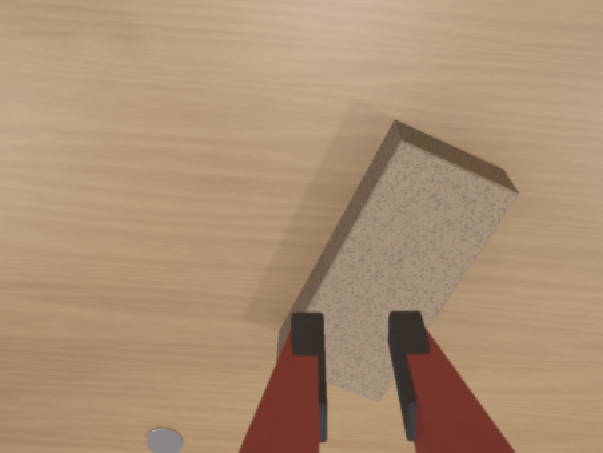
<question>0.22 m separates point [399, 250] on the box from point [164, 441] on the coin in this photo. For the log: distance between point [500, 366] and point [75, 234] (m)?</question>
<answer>0.267</answer>
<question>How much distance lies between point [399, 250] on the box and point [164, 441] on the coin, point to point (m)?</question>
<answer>0.22</answer>
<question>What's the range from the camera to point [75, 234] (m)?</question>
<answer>0.373</answer>
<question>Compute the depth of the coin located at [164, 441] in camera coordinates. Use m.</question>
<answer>0.441</answer>
